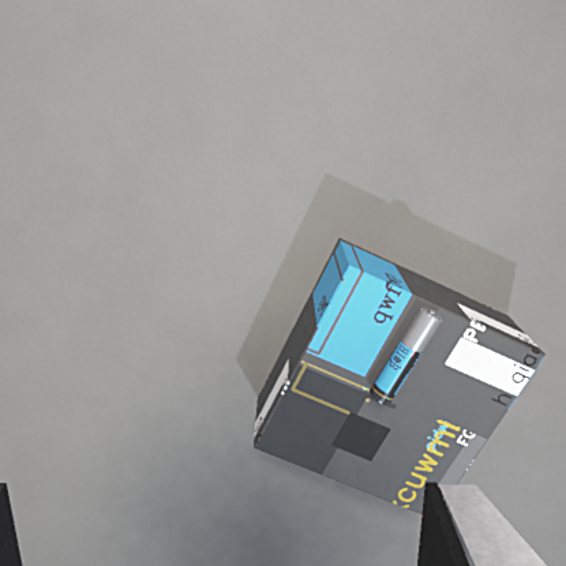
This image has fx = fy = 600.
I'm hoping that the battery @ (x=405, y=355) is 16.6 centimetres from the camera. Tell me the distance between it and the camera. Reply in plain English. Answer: The battery @ (x=405, y=355) sits about 25.2 centimetres away.
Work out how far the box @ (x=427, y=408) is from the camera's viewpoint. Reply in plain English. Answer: About 27.1 centimetres from the camera.
